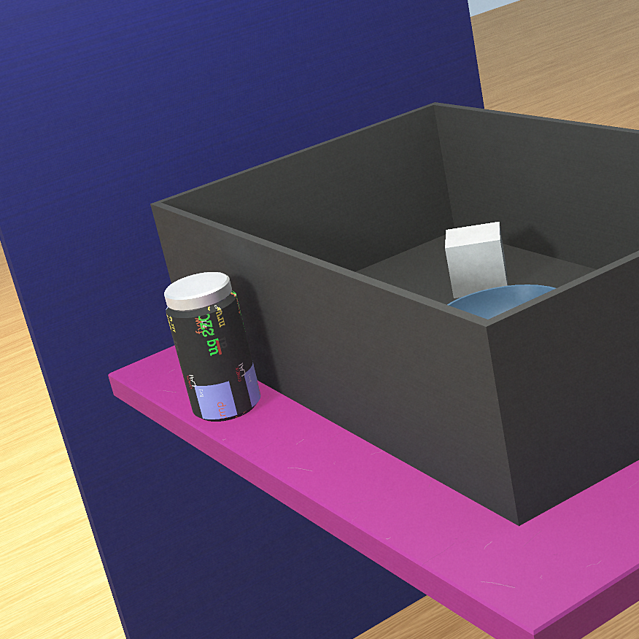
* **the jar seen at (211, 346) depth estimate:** 1211 mm
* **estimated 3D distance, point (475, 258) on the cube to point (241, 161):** 436 mm
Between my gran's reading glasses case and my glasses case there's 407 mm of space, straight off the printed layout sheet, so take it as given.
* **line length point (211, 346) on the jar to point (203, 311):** 36 mm
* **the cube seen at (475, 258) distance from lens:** 1391 mm
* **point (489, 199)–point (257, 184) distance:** 288 mm
